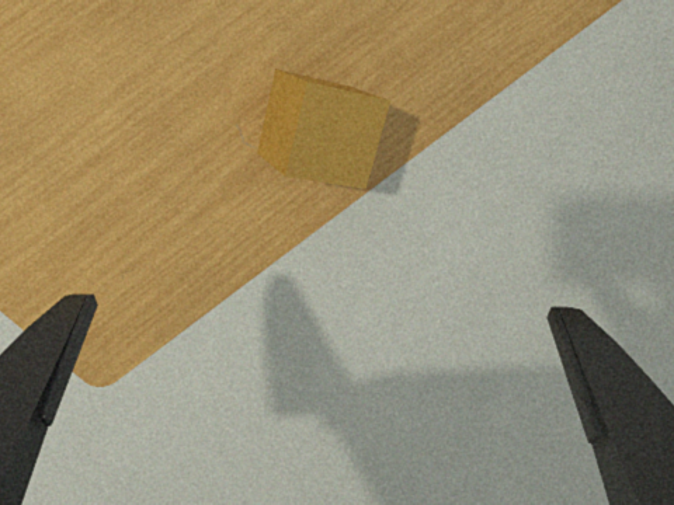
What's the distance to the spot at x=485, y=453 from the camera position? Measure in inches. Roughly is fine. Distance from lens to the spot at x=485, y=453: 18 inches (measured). 18 inches
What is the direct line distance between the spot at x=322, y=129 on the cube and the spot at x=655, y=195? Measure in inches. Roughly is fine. 11 inches
